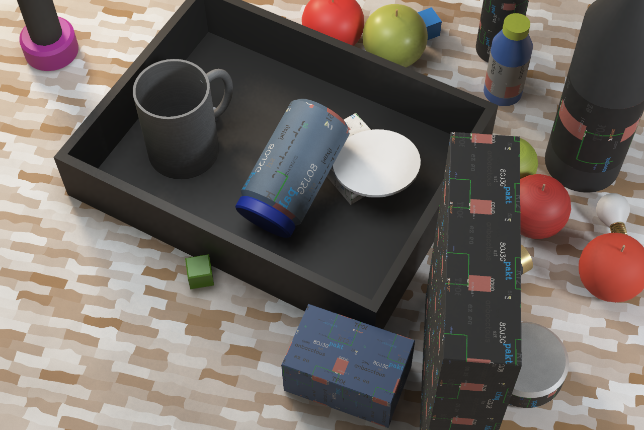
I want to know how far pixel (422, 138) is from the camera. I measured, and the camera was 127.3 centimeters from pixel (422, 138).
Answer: 127.3 centimeters.
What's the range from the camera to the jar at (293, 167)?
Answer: About 114.9 centimeters.
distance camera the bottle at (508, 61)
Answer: About 123.4 centimeters.
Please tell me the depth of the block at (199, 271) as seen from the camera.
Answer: About 115.1 centimeters.
